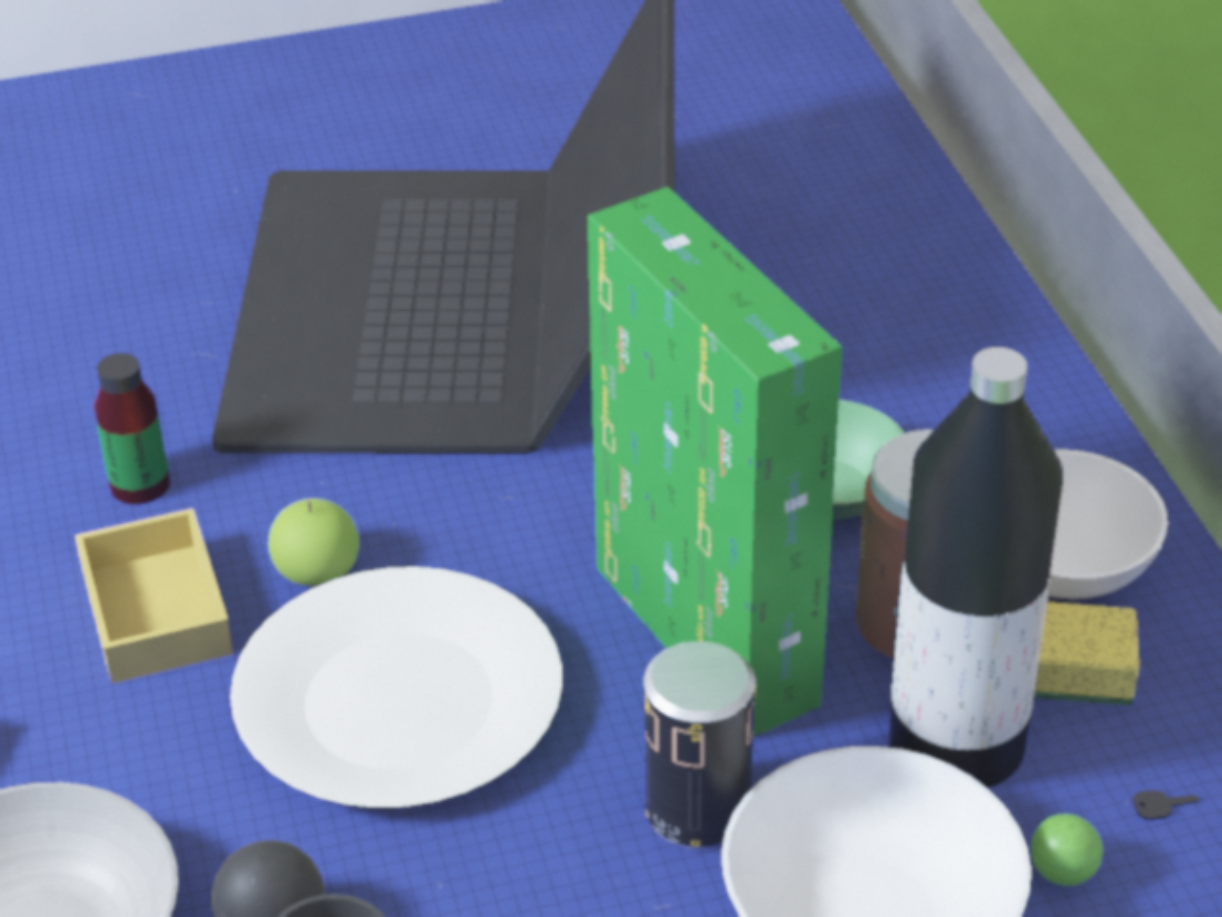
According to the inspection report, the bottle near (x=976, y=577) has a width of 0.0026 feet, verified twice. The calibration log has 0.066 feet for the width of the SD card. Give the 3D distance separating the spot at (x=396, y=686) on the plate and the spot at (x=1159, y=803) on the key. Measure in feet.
approx. 1.6 feet
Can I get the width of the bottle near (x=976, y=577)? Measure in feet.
That 0.0026 feet doesn't fit this picture. I'd estimate 0.3 feet.
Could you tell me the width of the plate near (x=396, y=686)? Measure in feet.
approx. 0.7 feet
